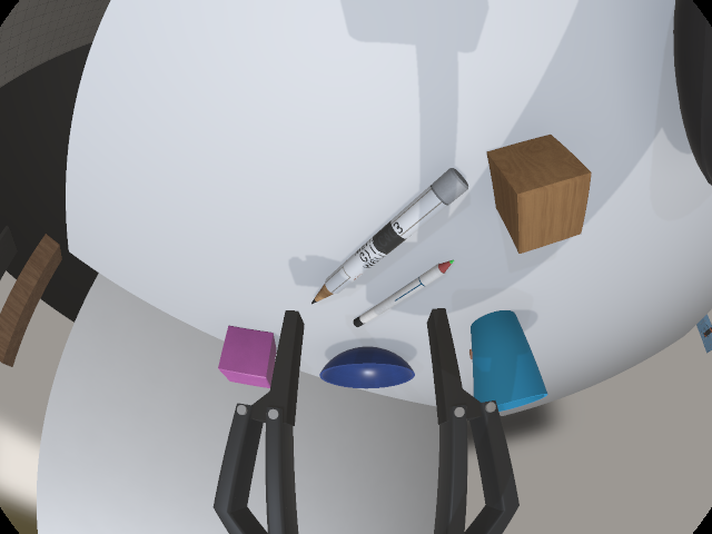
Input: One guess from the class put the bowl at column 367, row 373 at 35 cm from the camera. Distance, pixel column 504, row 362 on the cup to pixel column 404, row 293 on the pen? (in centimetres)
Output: 10 cm
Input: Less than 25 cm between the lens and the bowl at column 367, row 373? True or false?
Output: false
